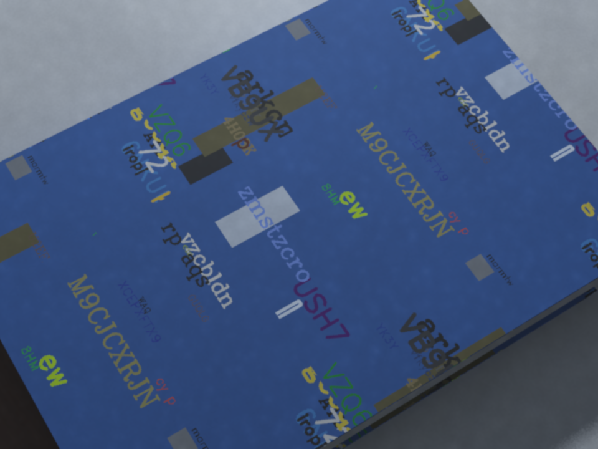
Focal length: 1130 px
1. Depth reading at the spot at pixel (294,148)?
~335 millimeters.
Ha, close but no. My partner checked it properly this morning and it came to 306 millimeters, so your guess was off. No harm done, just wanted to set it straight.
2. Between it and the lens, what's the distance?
306 millimeters.
